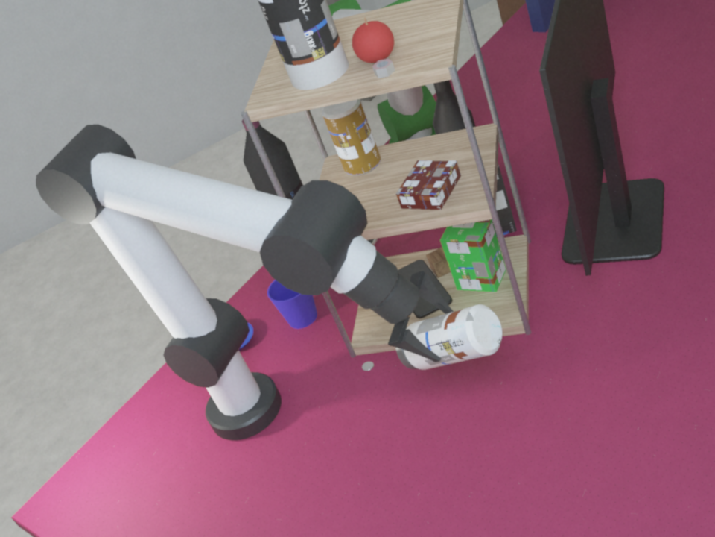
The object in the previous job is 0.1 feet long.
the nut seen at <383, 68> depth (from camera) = 4.3 feet.
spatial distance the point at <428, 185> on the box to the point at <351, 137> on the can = 0.6 feet.
